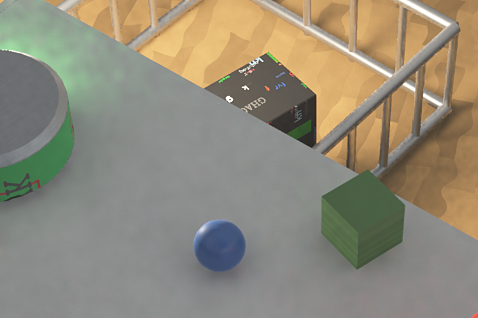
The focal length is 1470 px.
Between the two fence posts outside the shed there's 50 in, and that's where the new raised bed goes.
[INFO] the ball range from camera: 28 in
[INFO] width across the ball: 1 in
